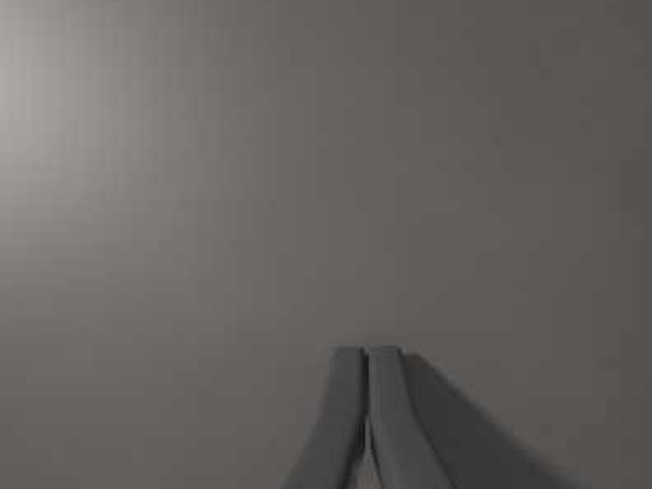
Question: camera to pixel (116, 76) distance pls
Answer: Pixel (116, 76) has a depth from the camera of 15.3 centimeters.

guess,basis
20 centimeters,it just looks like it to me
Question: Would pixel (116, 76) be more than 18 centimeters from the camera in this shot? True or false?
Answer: False

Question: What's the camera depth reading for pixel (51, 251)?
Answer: Pixel (51, 251) has a depth from the camera of 15.2 centimeters.

